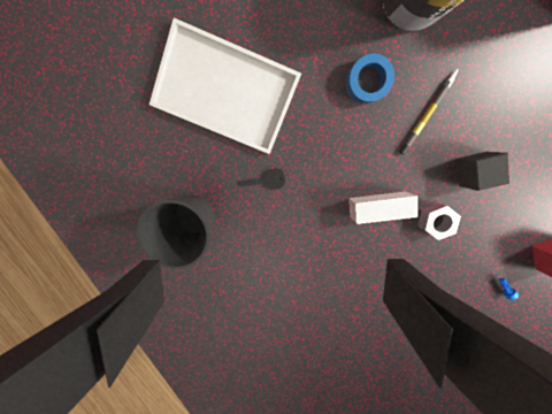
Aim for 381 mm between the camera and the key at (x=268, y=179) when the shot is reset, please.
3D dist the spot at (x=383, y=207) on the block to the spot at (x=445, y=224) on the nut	99 mm
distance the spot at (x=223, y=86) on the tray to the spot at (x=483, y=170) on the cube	317 mm
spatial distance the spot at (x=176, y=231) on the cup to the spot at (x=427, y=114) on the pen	341 mm
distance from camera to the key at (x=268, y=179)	359 mm
